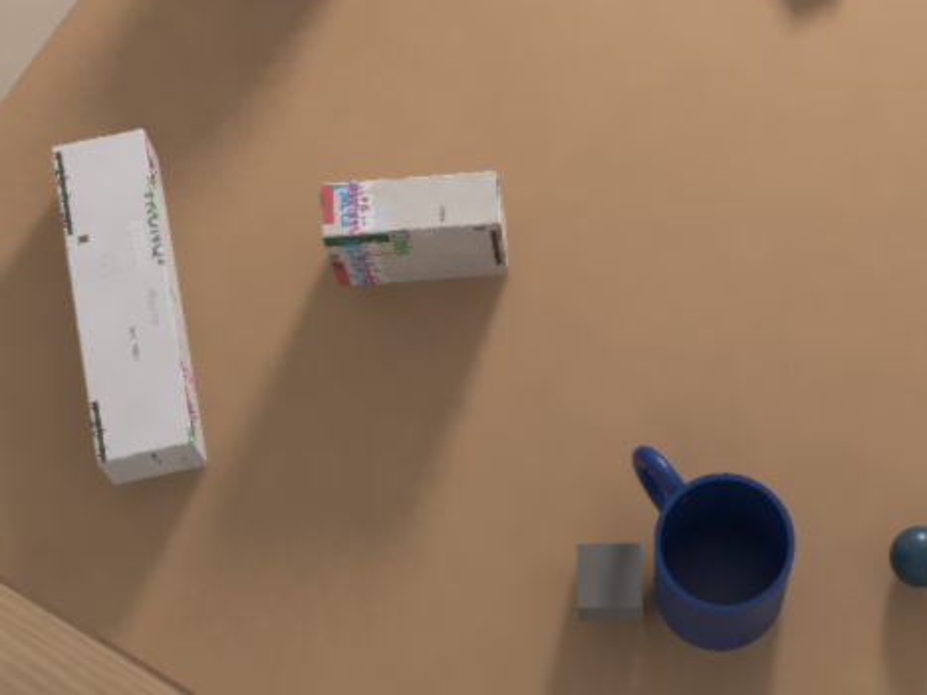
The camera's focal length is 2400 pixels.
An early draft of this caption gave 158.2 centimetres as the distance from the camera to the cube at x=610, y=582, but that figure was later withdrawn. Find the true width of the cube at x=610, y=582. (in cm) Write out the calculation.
Distance from the camera ≈ 117.8 cm
Edges: (578, 581), (642, 581)
Size in pixels = 642 − 578 = 64 px
Actual size = distance from the camera × size in pixels ÷ focal length = 117.8 × 64 ÷ 2400 = 3.1 cm
